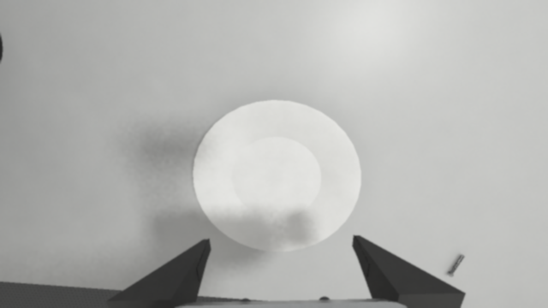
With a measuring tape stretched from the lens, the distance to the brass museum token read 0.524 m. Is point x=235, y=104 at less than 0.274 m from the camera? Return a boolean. true
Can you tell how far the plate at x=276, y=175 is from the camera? 0.233 m
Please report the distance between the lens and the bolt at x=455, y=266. 0.262 m
